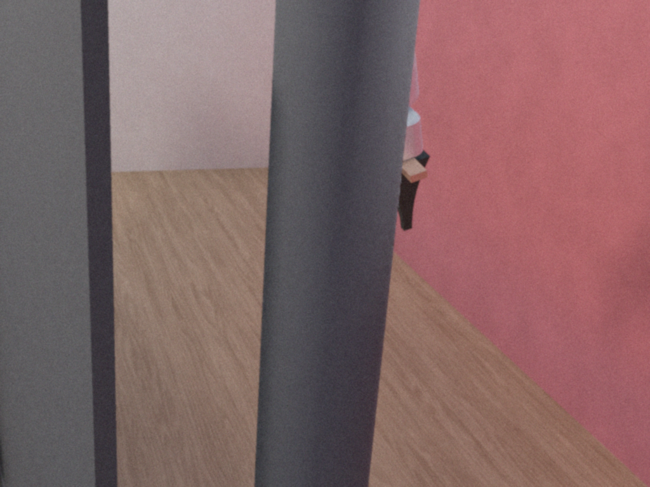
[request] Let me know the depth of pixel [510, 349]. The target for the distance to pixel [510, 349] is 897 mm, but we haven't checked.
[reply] 1189 mm
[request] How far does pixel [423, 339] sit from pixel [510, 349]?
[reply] 226 mm
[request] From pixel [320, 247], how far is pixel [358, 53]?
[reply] 62 mm
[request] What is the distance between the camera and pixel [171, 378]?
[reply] 893 mm
